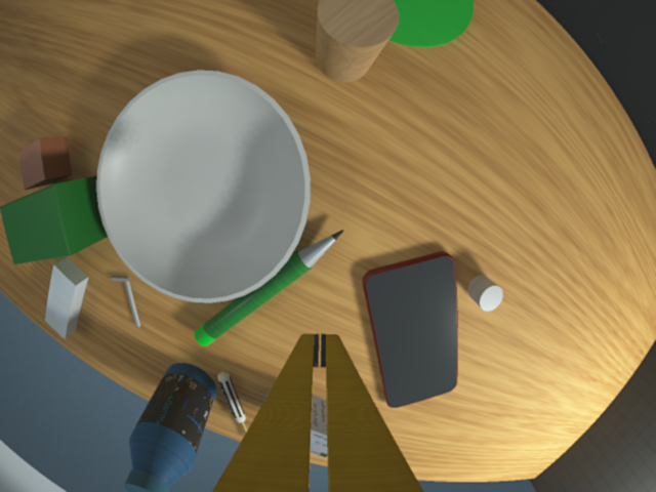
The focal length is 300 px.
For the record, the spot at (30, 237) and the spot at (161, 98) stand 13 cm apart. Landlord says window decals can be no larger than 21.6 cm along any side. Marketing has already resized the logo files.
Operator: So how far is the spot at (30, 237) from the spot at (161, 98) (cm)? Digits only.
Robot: 13
